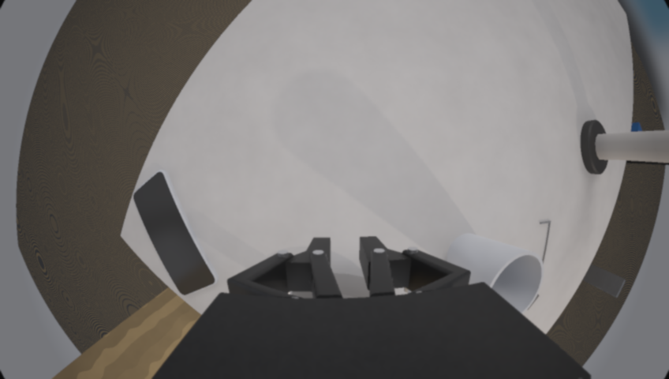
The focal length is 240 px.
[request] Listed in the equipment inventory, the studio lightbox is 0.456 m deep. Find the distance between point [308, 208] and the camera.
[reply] around 0.236 m
